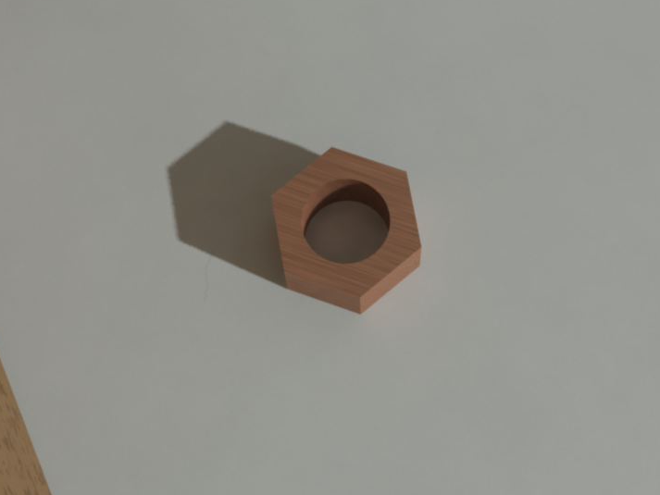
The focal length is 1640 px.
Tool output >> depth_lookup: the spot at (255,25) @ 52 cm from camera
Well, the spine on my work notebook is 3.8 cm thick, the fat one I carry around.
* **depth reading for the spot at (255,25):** 52 cm
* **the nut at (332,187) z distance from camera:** 48.8 cm
